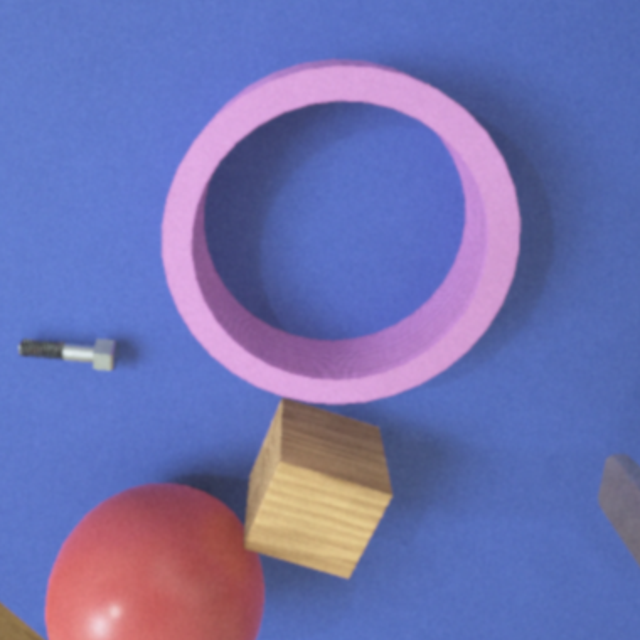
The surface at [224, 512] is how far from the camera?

Roughly 205 mm.

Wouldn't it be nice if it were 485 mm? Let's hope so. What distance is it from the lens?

Somewhere near 205 mm.

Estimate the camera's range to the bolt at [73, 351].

Its depth is about 197 mm.

